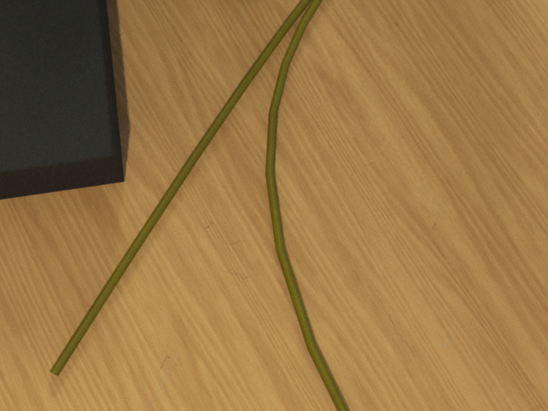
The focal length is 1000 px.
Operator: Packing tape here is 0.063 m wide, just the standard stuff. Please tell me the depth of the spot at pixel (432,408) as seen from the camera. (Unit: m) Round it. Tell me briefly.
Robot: 0.46 m or so.
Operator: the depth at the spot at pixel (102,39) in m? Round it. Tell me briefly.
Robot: 0.5 m, roughly.
